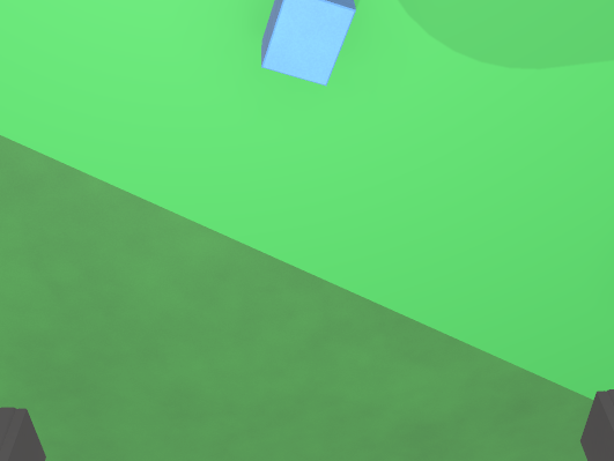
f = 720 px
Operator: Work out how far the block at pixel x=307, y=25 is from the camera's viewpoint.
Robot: About 268mm from the camera.
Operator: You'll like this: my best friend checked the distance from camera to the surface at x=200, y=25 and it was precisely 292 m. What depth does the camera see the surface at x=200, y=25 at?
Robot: About 292mm, going by the photo. Is 292 m a typo?
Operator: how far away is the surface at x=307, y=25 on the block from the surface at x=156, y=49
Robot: About 68mm apart.
